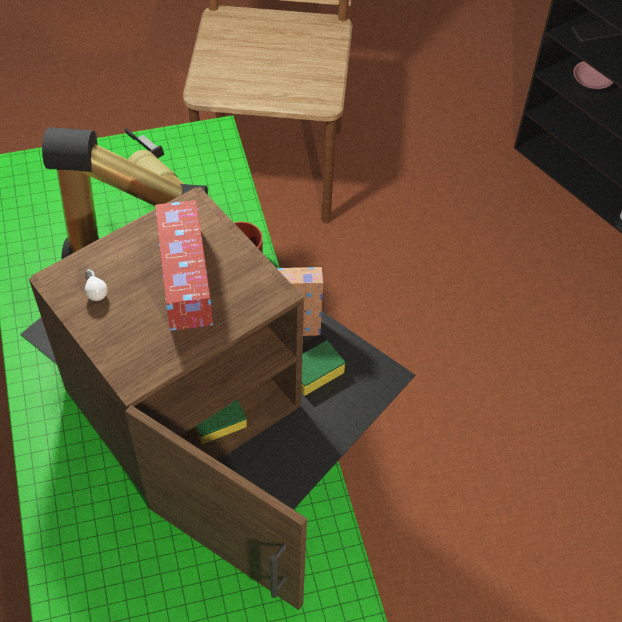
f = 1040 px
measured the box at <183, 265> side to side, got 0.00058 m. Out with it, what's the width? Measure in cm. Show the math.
0.00058 m can't be right, so I'll go by the picture.
Depth ≈ 166.9 cm
Opposite edges: (162, 267), (204, 262)
Span in pixels = √((204 − 162)² + (267 − 262)²) = 42 px
Actual span = depth × span in pixels ÷ focal length = 166.9 × 42 ÷ 1040 = 6.7 cm
